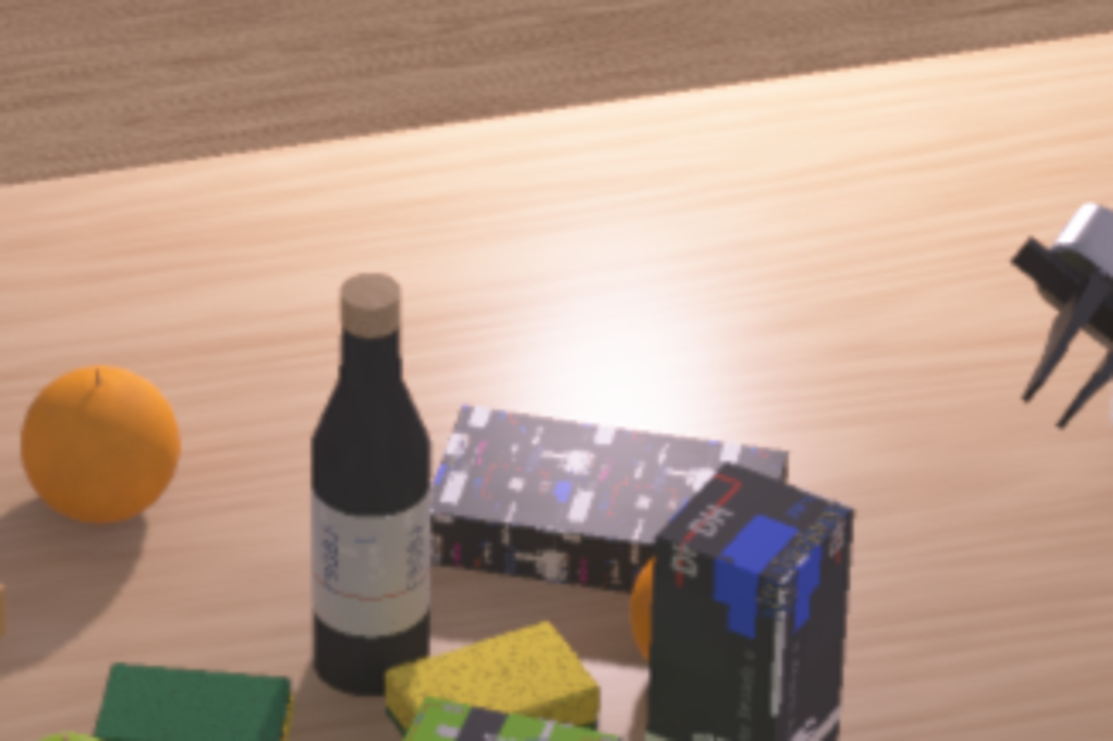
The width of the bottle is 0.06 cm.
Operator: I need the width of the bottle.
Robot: Roughly 0.06m. The 0.06 cm figure must have the wrong number or unit.
